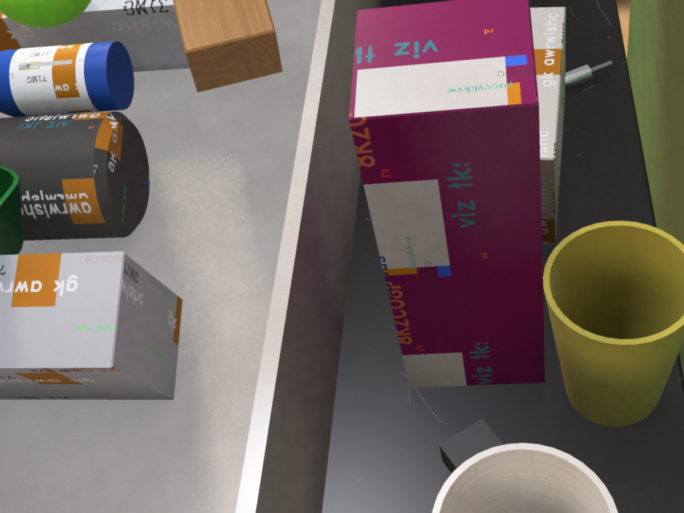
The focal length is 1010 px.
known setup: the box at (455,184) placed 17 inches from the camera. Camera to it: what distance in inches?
17 inches
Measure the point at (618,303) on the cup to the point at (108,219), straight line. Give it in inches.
~12.2 inches
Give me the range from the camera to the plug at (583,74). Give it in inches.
~27 inches
